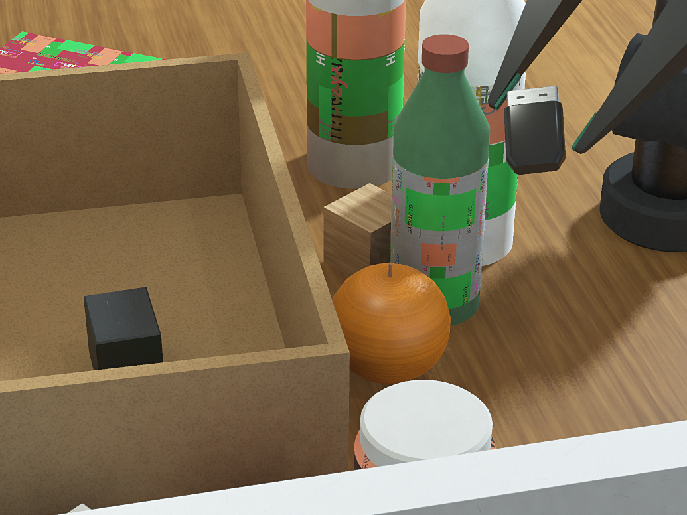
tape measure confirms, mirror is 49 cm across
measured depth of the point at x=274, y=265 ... 114.3 cm
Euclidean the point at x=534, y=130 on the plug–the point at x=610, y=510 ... 40.9 cm
